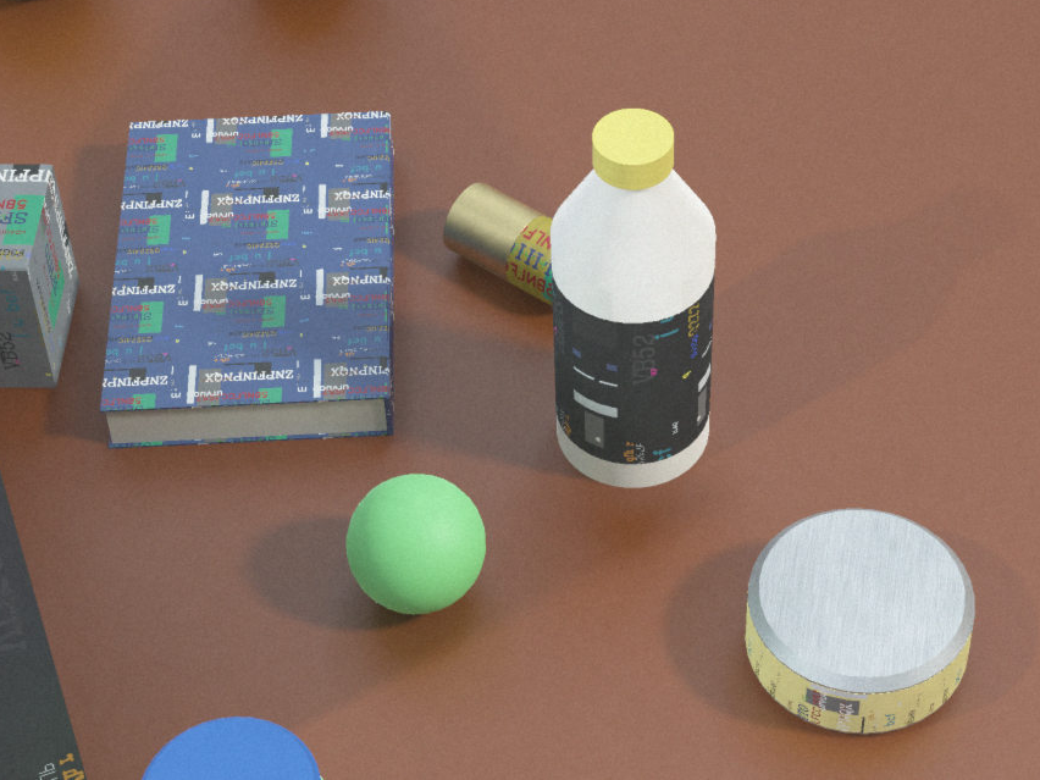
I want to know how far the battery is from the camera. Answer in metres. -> 1.092 meters
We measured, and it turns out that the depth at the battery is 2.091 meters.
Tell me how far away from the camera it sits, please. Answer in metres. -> 2.091 meters
